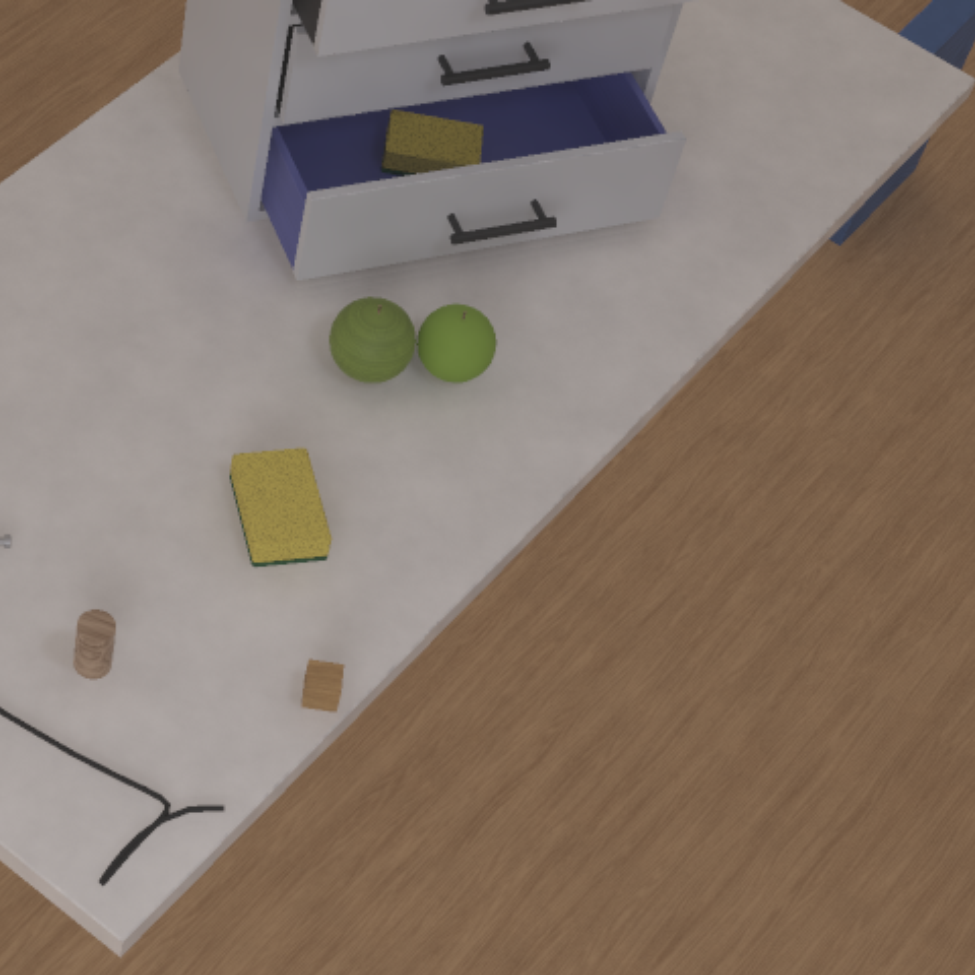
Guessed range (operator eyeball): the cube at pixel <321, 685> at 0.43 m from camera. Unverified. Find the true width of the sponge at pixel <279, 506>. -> 0.08 m
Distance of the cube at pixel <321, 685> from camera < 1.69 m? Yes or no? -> no
